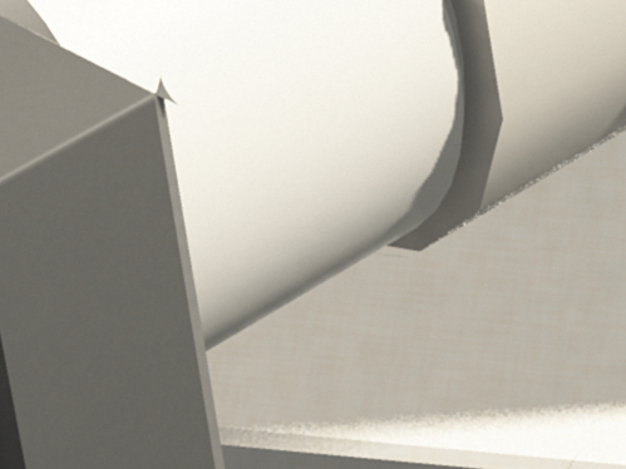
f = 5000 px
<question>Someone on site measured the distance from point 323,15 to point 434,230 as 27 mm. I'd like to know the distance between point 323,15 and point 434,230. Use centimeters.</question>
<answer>2.7 cm.</answer>
